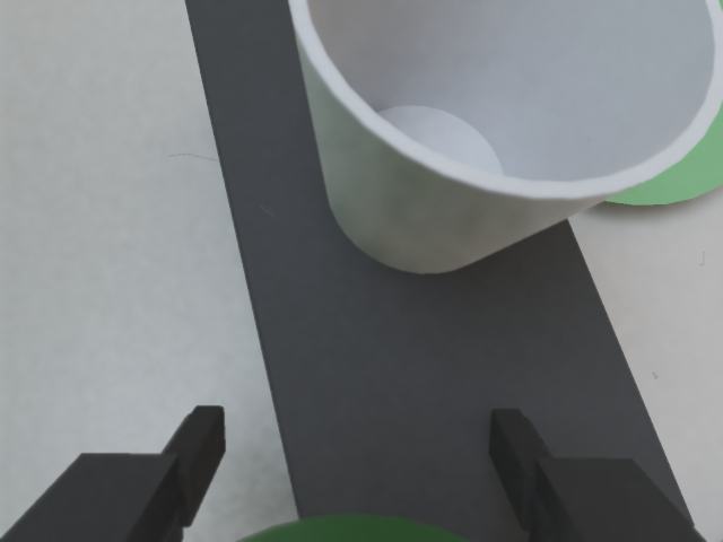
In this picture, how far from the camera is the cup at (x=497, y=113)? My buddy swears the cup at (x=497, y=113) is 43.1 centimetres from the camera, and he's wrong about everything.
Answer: ~17.1 centimetres
